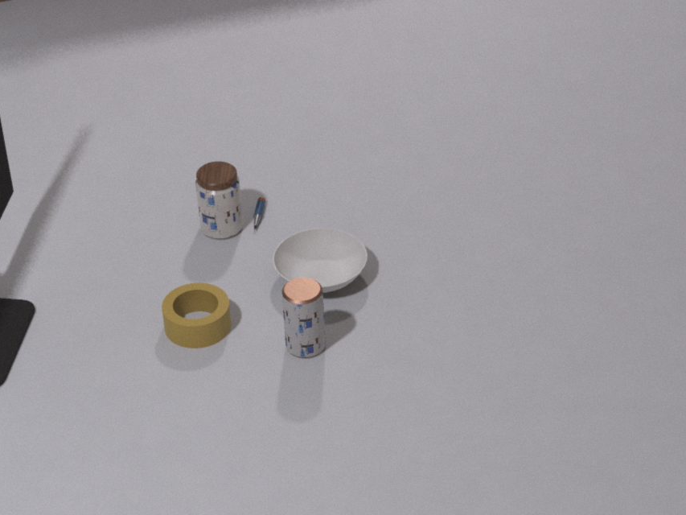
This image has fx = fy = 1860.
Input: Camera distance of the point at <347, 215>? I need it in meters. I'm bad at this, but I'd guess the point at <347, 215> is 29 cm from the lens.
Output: 3.34 metres.
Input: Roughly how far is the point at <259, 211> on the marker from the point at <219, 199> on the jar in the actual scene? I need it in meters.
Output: 0.12 metres.
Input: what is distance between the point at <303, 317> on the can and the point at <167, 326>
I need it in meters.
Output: 0.24 metres.
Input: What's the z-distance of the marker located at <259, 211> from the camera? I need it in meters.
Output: 3.34 metres.
